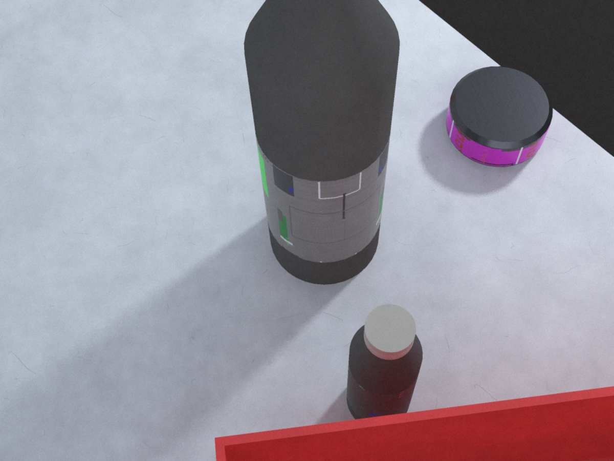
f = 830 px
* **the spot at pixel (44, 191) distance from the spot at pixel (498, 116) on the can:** 38.4 centimeters
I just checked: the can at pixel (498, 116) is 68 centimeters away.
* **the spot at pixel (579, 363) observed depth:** 61.6 centimeters
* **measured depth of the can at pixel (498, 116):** 68 centimeters
